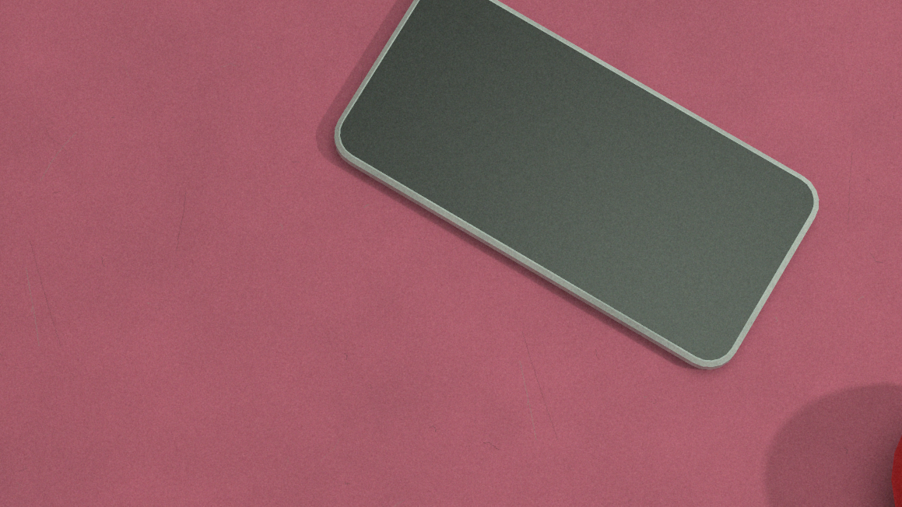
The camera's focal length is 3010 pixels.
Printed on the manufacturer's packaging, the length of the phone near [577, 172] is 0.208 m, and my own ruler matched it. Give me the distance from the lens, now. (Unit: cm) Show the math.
True span: about 20.8 cm (your figure)
Edges: (380, 55), (774, 286)
Span in the image = sqrt((774 - 380)^2 + (286 - 55)^2) = 457 px
Depth = focal length * true span / span in the image = 3010 * 20.8 / 457 = 137.0 cm
